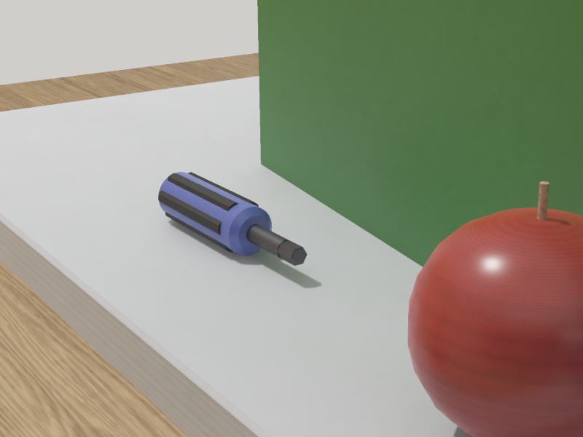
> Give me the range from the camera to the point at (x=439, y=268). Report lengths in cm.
28.1 centimeters
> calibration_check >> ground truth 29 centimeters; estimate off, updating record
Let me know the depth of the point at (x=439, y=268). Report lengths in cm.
29 centimeters
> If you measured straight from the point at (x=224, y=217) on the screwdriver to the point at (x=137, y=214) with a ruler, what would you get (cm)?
7.8 centimeters
